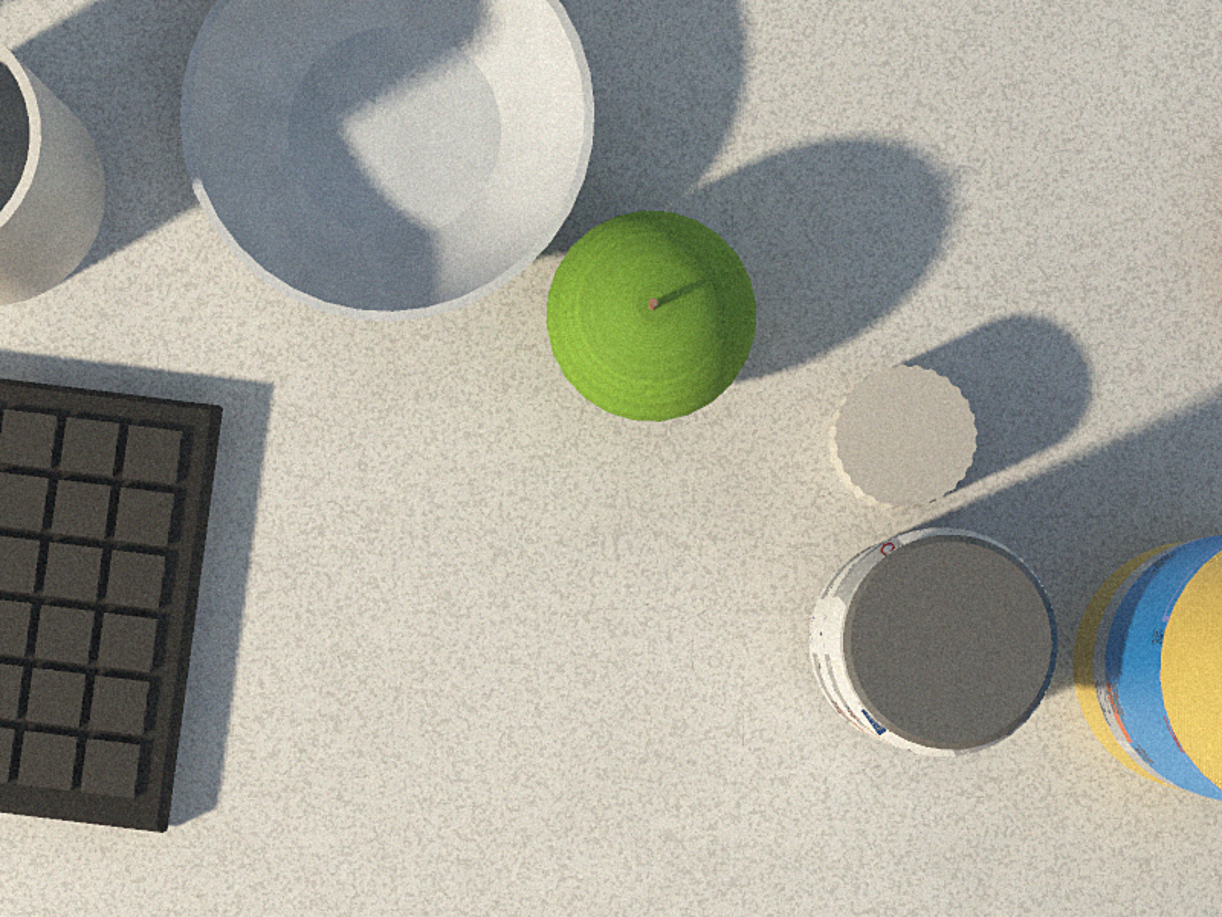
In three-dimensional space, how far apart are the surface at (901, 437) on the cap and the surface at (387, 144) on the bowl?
roughly 182 mm
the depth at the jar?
roughly 838 mm
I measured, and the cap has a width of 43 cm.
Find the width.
About 43 mm, going by the photo. Is 43 cm a typo?
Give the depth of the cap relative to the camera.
roughly 925 mm
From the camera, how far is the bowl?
roughly 953 mm
